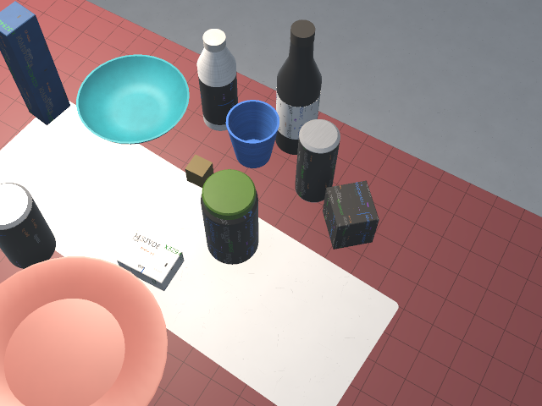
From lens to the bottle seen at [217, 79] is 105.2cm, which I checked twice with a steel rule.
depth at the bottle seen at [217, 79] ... 105.2cm
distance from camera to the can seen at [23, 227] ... 94.1cm
